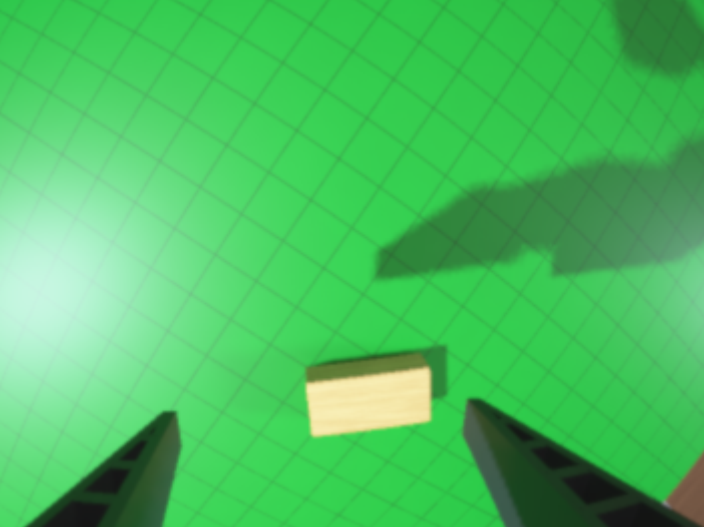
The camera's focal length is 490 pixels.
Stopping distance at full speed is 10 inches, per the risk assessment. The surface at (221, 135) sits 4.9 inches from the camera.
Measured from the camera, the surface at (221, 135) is 4.9 inches away.
